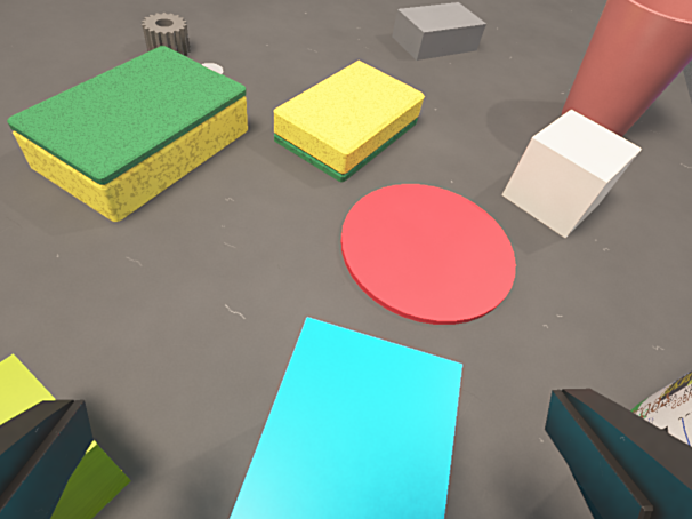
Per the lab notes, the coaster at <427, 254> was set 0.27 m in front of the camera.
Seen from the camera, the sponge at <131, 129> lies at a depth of 0.26 m.
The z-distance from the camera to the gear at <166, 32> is 0.35 m.
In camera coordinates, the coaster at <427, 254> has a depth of 0.27 m.
